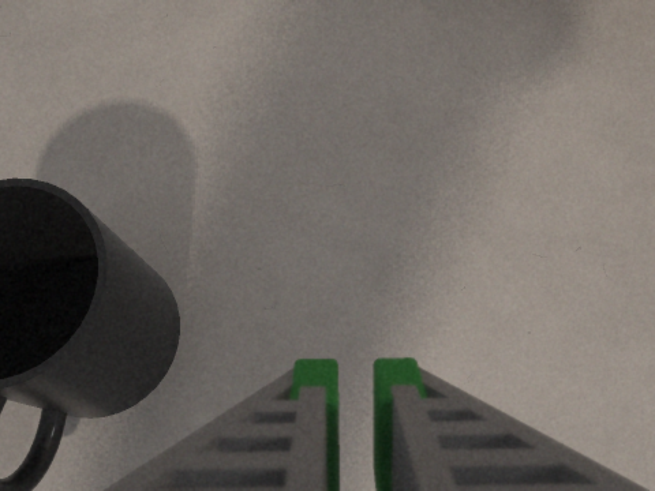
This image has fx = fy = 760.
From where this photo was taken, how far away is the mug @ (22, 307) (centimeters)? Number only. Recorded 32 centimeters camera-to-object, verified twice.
32
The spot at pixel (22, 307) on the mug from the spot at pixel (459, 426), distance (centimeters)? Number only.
27.8
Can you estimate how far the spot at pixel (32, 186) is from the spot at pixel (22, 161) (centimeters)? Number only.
11
